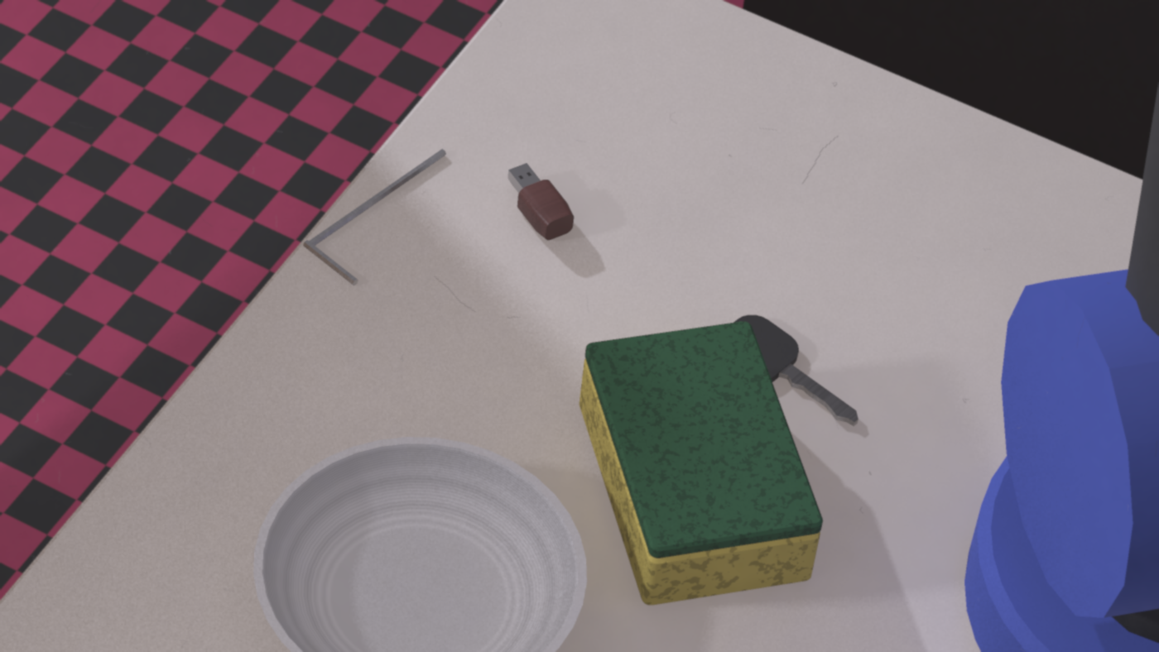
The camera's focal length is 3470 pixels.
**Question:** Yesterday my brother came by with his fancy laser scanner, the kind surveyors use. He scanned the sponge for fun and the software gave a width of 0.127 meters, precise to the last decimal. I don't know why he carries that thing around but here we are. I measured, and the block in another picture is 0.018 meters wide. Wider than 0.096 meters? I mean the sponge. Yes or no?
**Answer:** Yes

